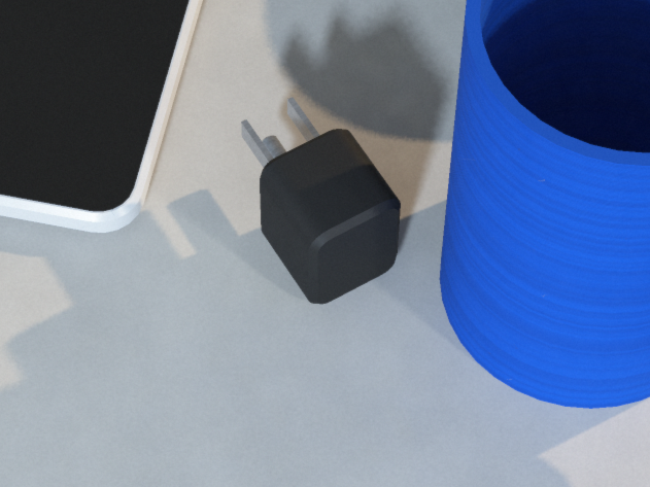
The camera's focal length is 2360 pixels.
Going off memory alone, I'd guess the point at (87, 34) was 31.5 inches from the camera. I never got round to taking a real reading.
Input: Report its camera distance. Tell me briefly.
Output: Somewhere near 23.3 inches.
